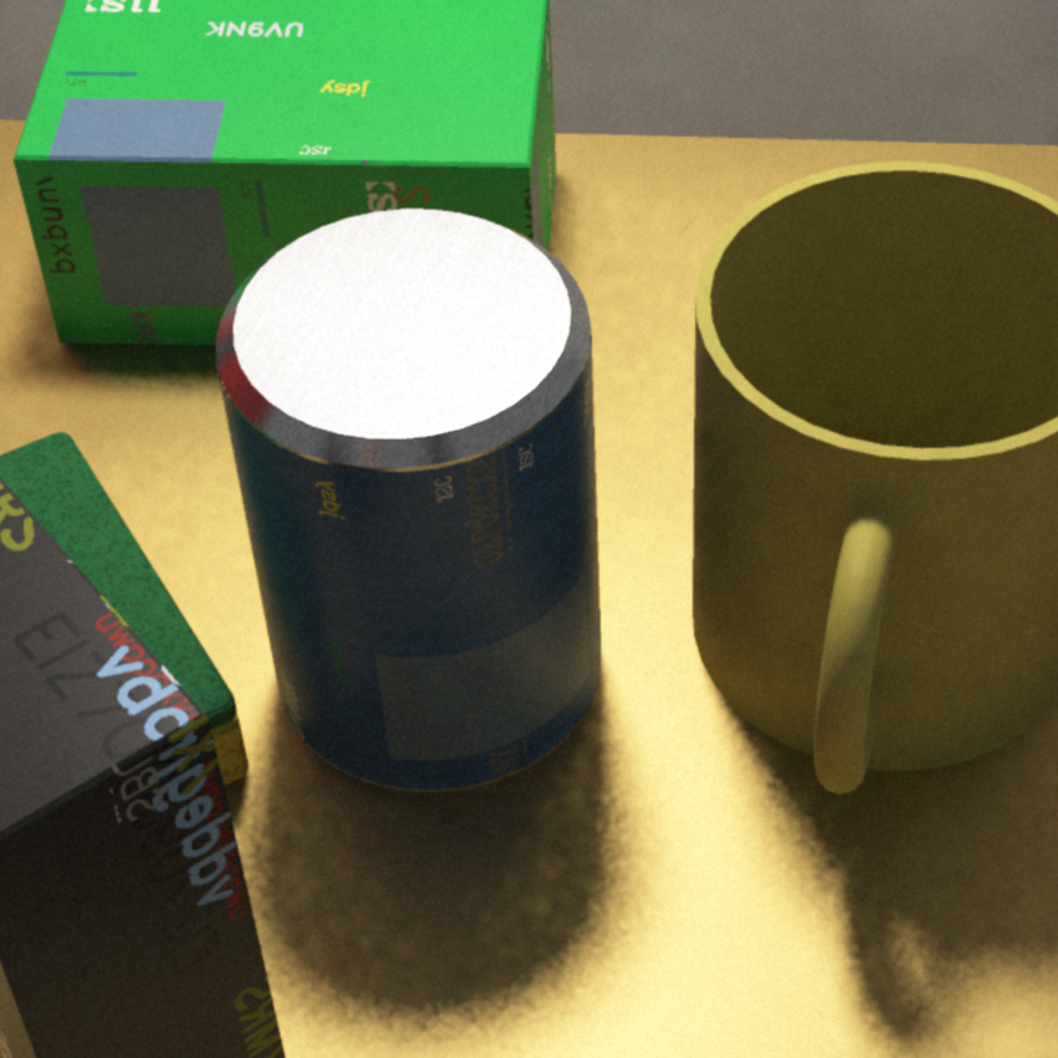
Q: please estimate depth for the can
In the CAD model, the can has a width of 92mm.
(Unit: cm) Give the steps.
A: True size ≈ 9.2 cm, as given
Opposite edges: (244, 506), (595, 495)
Apparent size = √((595 - 244)² + (506 - 495)²) = 351 px
Focal length ≈ 2430 px
Distance = focal length × true size / apparent size = 2430 × 9.2 / 351 = 63.7 cm
